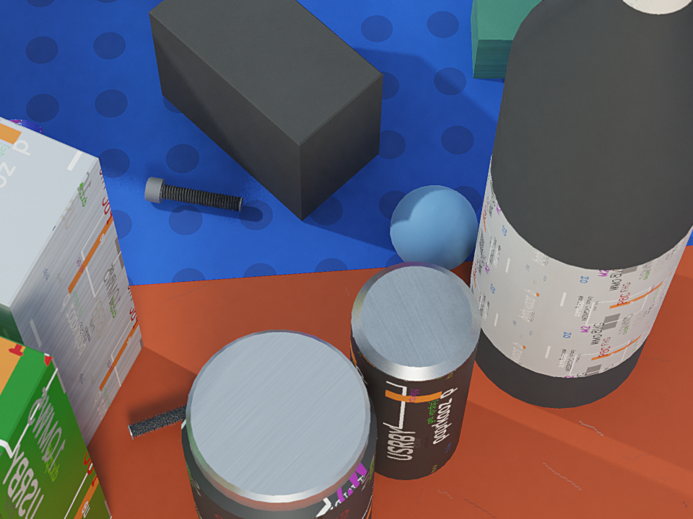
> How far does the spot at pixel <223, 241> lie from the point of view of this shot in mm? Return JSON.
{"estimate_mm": 883}
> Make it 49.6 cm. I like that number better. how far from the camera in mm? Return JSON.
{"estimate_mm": 883}
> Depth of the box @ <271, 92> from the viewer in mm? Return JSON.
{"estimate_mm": 829}
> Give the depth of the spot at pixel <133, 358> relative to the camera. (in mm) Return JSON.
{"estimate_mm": 851}
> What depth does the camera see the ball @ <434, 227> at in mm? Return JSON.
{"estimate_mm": 841}
